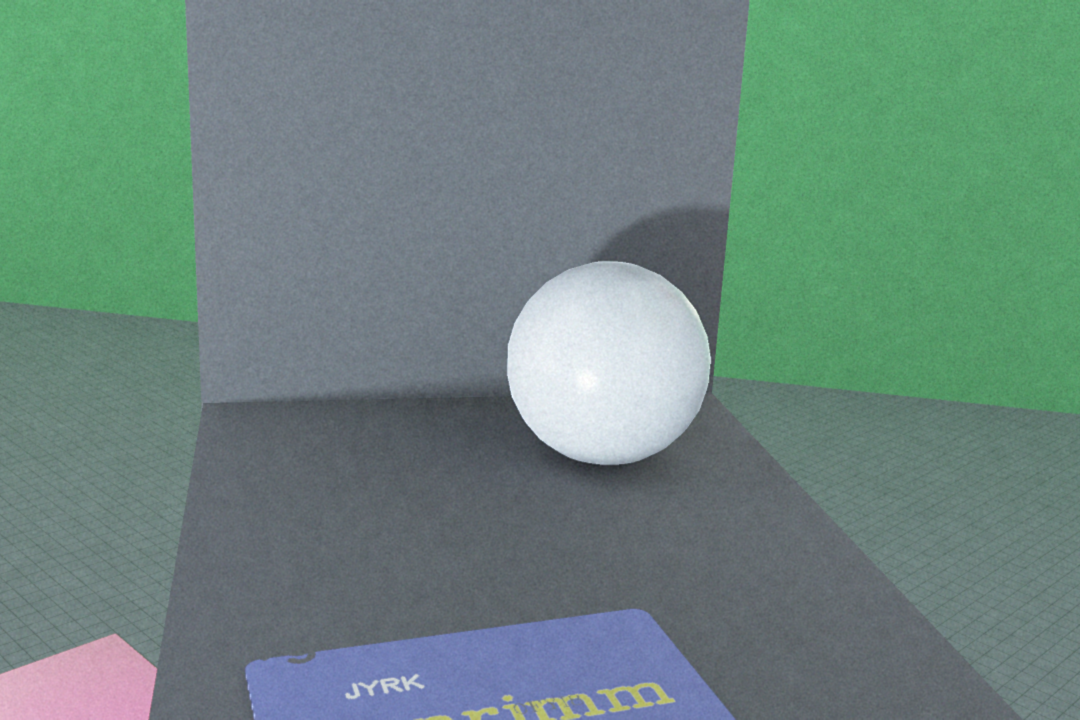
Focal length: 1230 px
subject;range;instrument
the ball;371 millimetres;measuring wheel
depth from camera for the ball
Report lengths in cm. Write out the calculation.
Depth = 37.1 cm (your figure)
There's nothing to calculate: the depth is 37.1 cm.
